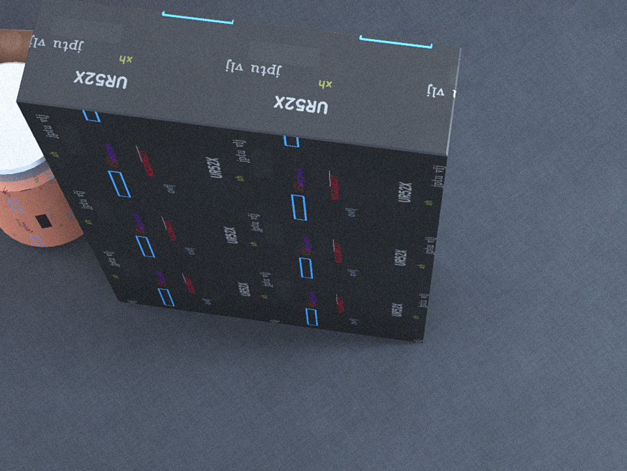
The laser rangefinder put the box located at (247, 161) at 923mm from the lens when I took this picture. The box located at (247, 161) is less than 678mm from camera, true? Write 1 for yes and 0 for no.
0
